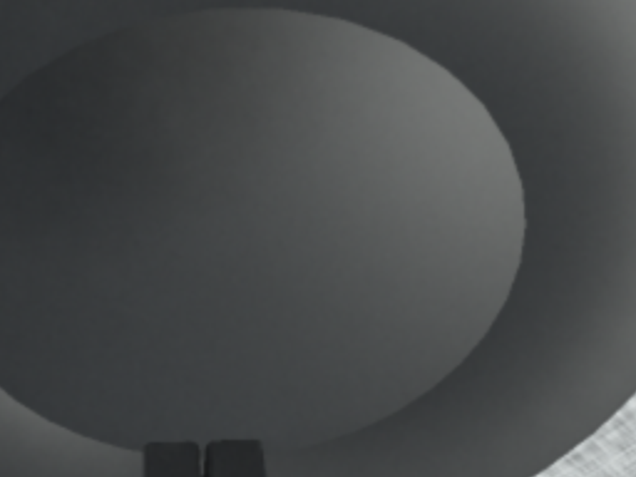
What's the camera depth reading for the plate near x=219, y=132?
approx. 12.4 cm
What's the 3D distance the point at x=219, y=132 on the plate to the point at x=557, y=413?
approx. 11.1 cm
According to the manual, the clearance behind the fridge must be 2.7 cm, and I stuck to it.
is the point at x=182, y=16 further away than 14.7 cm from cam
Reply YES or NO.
NO
